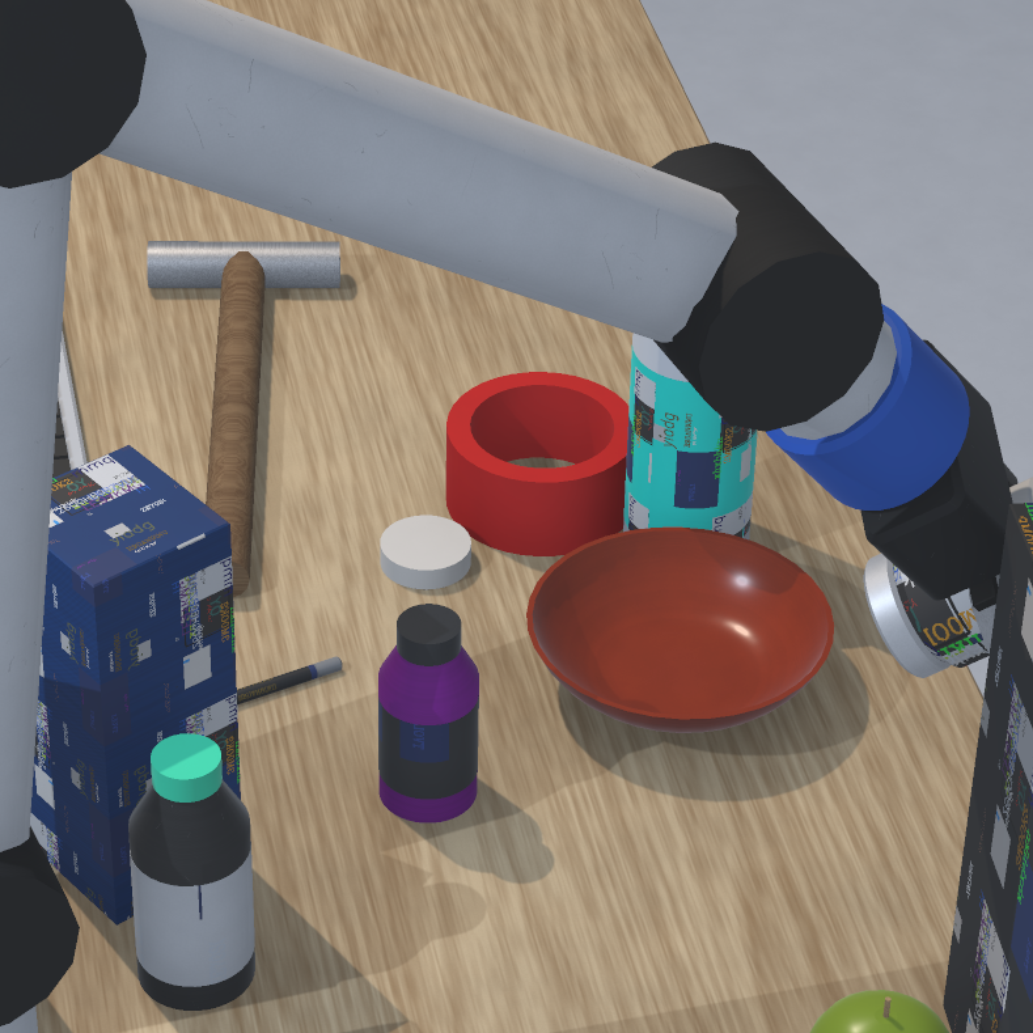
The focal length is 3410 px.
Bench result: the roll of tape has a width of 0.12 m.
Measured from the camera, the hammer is 2.42 m away.
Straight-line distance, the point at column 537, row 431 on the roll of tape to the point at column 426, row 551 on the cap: 0.15 m.
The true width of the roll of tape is 0.12 m.
